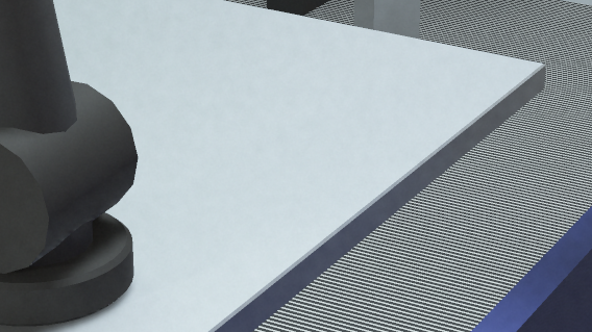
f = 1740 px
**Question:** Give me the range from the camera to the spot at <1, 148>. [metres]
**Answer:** 1.23m

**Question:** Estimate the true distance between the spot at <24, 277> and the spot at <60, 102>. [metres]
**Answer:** 0.13m

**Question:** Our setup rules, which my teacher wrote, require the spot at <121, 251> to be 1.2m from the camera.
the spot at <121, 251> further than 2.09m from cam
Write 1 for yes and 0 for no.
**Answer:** 0

